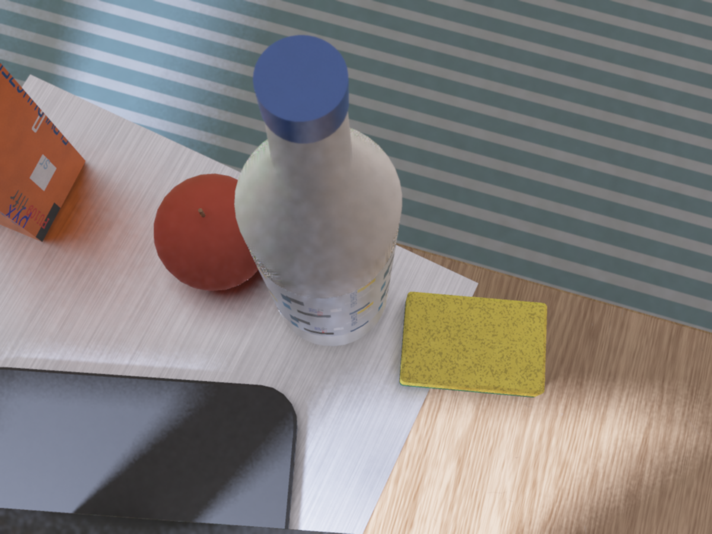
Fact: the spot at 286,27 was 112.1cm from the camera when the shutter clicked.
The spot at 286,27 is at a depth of 112.1cm.
